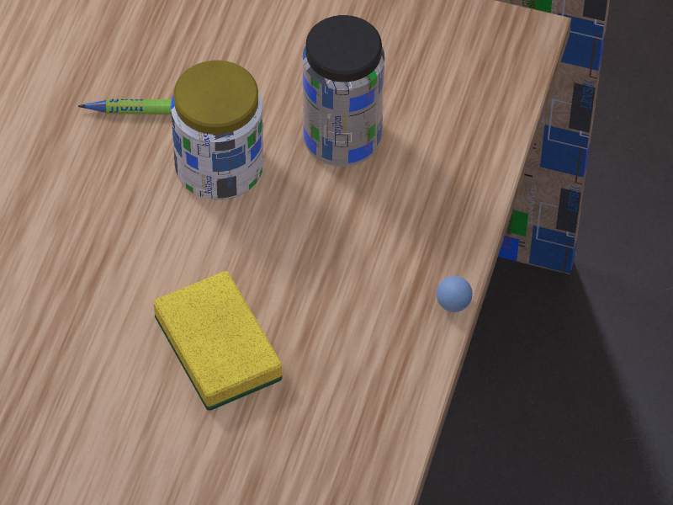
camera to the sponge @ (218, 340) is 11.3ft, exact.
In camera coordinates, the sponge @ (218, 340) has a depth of 11.3ft.
